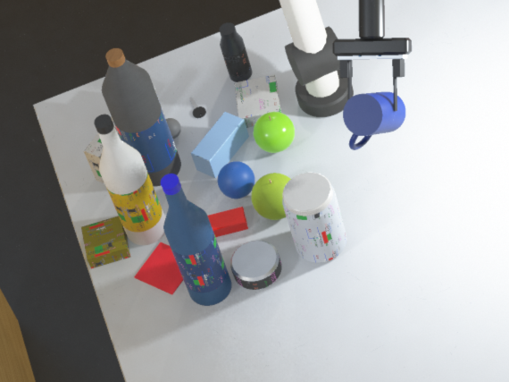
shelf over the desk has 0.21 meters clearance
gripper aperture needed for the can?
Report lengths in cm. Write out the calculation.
Distance ≈ 289.0 cm
Edges: (233, 272), (279, 257)
Apparent span = √((279 - 233)² + (272 - 257)²) = 48 px
Focal length ≈ 1700 px
True span = distance · apparent span / focal length = 289.0 · 48 / 1700 = 8.2 cm
